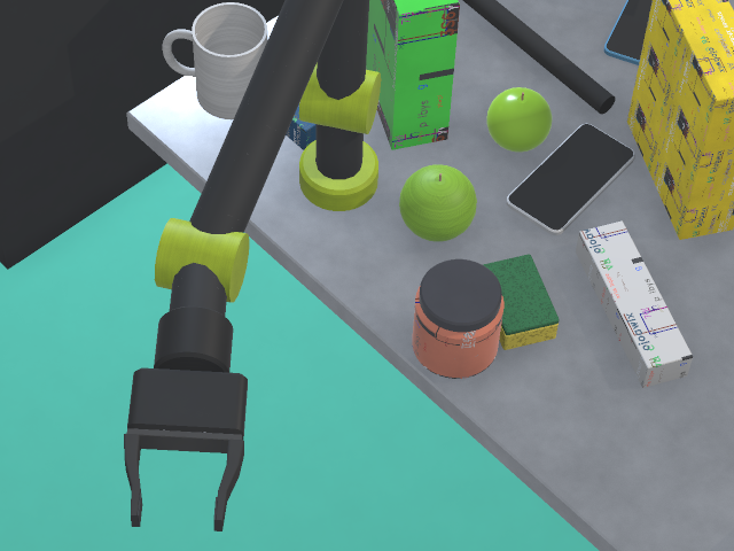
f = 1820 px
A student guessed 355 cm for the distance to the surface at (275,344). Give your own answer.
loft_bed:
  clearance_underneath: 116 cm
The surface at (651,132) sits 196 cm from the camera.
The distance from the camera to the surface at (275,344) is 261 cm.
